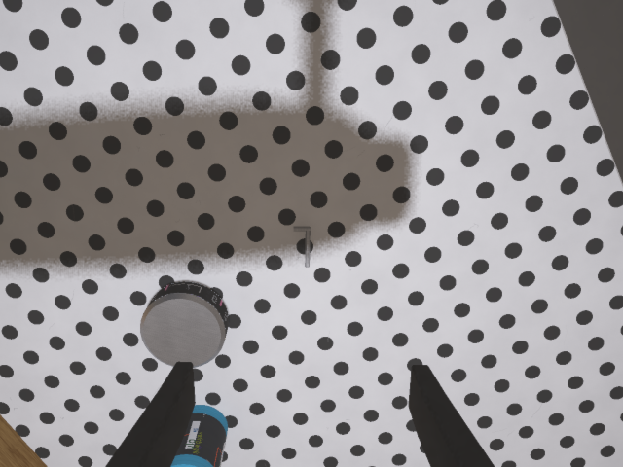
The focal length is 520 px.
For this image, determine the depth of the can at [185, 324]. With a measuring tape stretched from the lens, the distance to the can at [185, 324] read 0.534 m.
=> 0.534 m
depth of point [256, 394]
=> 0.608 m
